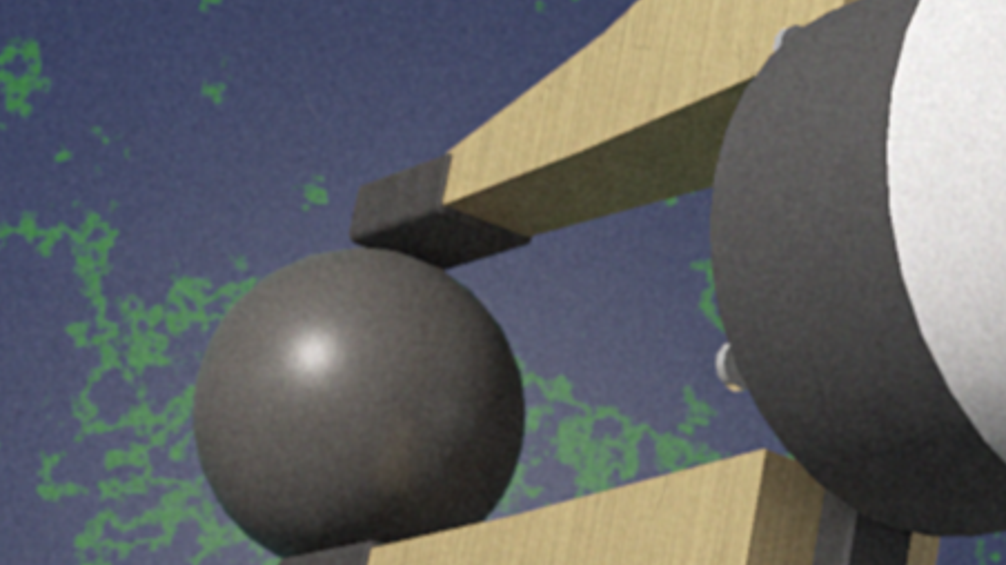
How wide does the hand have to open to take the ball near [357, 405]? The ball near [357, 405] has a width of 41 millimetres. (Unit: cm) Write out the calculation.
Real span = 4.1 cm, as given
Answer: 4.1 cm
